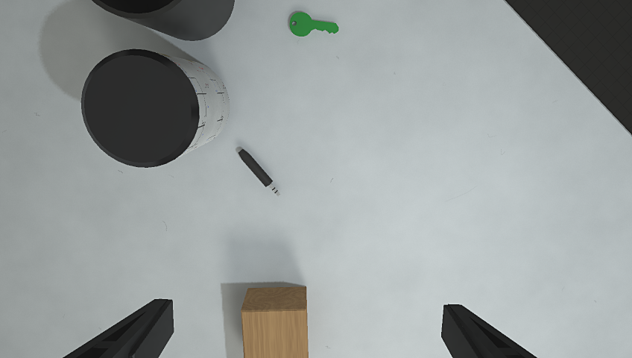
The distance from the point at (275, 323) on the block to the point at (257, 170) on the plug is 135 millimetres.
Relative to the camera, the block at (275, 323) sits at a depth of 364 millimetres.
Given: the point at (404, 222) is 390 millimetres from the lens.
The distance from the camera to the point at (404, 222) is 390 millimetres.
